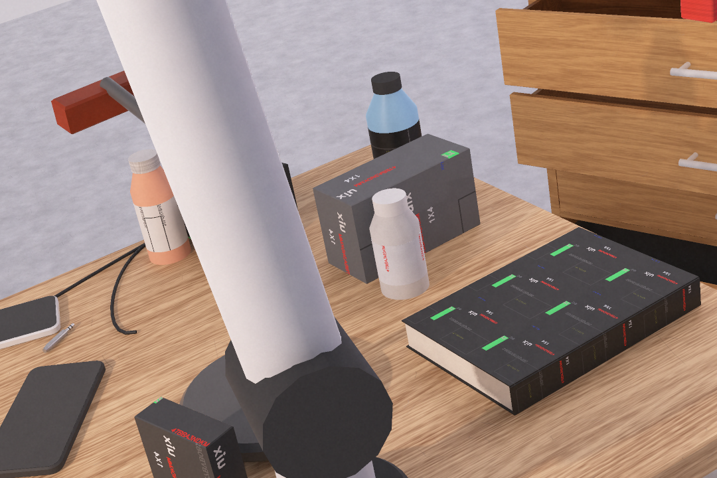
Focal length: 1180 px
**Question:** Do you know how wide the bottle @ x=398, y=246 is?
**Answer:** about 1.7 in

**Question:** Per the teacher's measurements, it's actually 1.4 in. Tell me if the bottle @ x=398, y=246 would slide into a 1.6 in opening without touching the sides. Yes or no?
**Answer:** yes

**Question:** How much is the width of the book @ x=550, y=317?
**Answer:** about 6.6 in

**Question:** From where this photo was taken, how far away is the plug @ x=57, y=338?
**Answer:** about 36.1 in

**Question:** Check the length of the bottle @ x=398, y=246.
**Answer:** about 3.3 in

